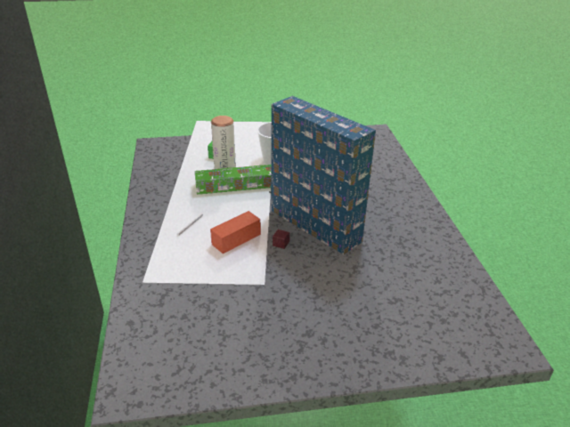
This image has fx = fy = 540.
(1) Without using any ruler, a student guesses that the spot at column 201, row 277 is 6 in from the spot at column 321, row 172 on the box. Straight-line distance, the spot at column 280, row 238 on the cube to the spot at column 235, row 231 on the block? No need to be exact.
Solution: 4 in.
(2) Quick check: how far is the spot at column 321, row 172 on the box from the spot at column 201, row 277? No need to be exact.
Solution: 12 in.
